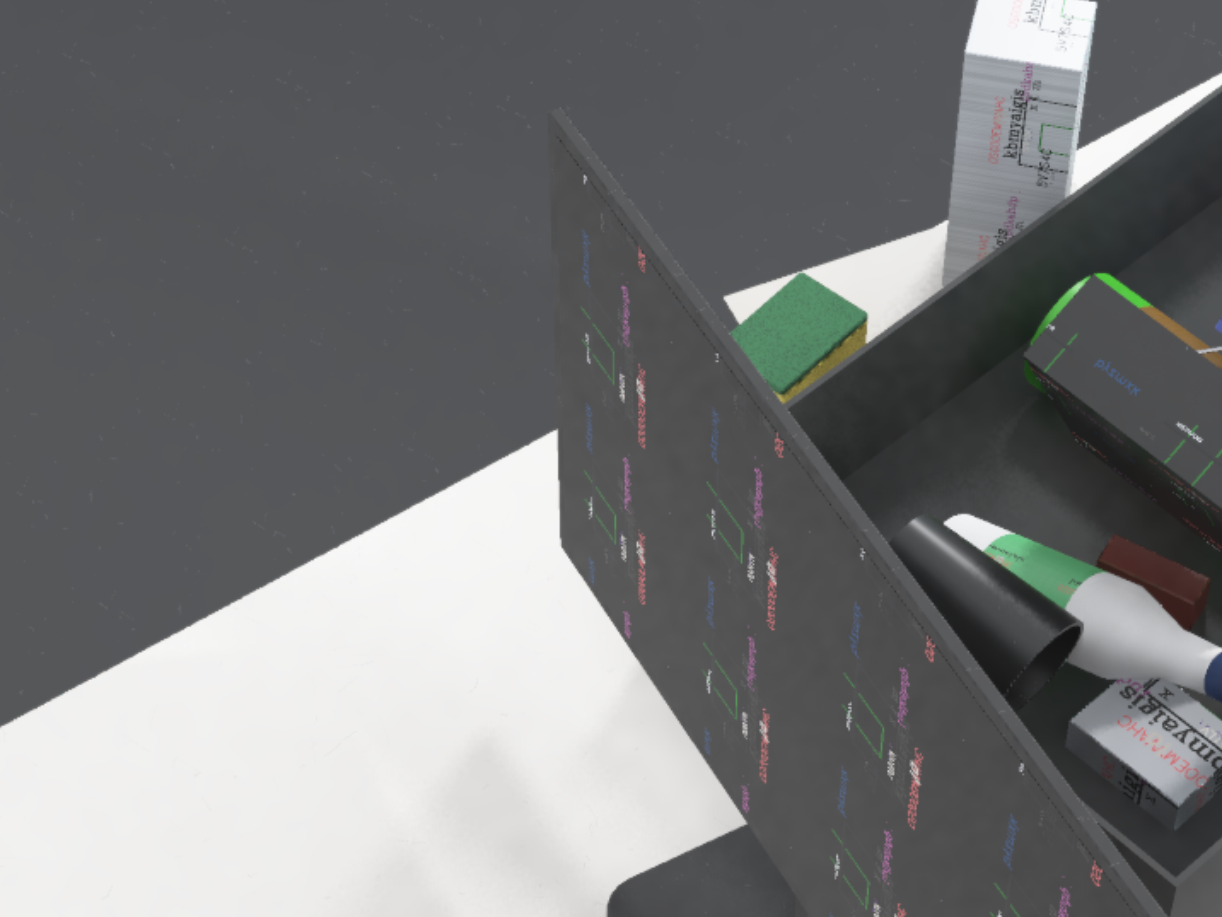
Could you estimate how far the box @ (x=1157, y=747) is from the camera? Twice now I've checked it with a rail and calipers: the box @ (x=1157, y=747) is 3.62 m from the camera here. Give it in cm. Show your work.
Distance from the camera = 362.0 cm (your figure)
No estimate is needed, so the answer is 362.0 cm.
